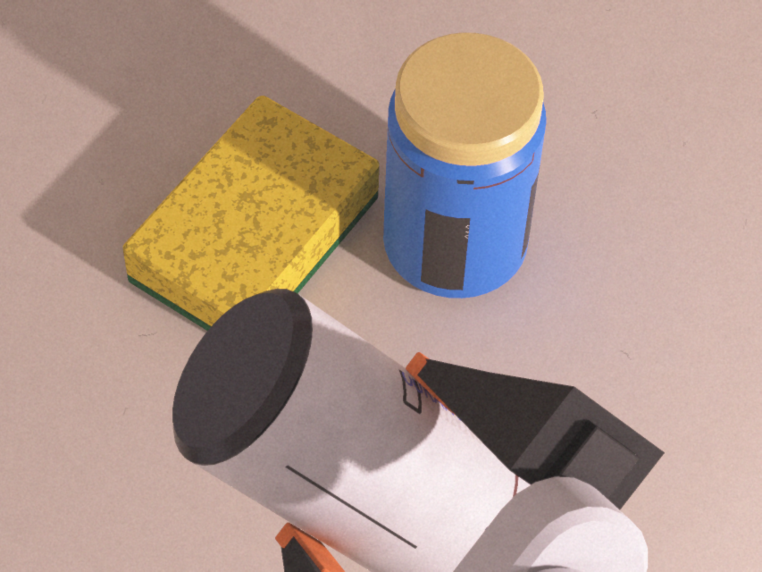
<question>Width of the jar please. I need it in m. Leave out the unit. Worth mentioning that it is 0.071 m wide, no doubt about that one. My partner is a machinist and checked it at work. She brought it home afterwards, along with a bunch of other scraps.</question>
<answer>0.071</answer>
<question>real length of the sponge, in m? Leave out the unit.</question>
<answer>0.12</answer>
